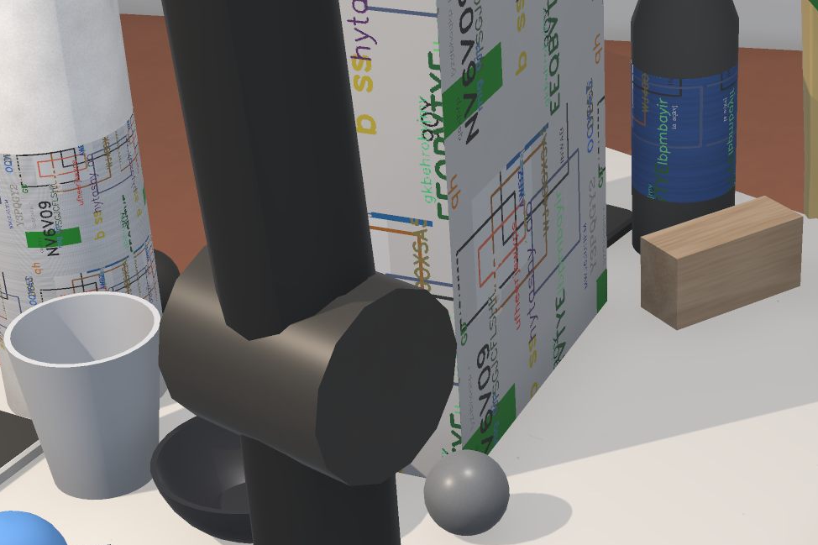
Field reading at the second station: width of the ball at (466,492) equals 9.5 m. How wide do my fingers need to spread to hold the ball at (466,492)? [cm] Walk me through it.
9.5 m can't be right, so I'll go by the picture.
Distance from the camera: about 90.6 cm
Endpoints: (424, 492), (509, 492)
Size in the image = 509 - 424 = 85 px
Focal length: about 1970 px
Physical size = distance from the camera * size in the image / focal length = 90.6 * 85 / 1970 = 3.9 cm
